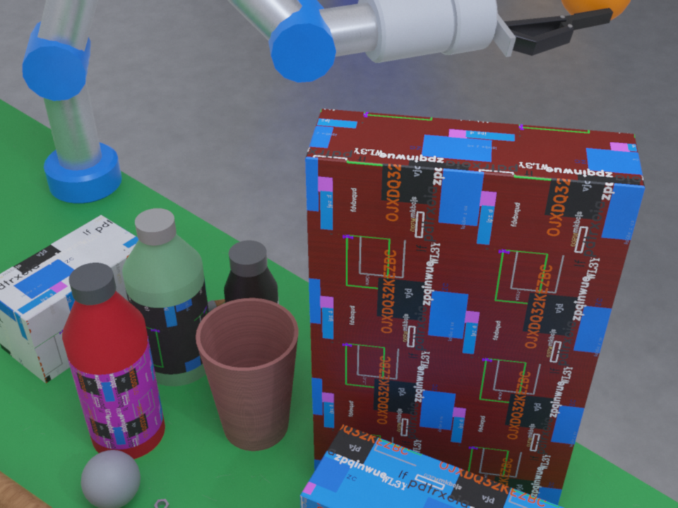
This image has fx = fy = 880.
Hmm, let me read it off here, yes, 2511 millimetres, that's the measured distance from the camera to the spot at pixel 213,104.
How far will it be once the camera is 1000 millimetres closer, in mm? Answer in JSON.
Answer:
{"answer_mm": 1511}
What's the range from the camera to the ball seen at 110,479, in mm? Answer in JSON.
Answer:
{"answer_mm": 639}
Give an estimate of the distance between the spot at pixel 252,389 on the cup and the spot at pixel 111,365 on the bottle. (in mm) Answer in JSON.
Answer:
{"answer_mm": 101}
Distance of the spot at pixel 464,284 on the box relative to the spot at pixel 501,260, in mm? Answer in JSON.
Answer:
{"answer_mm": 29}
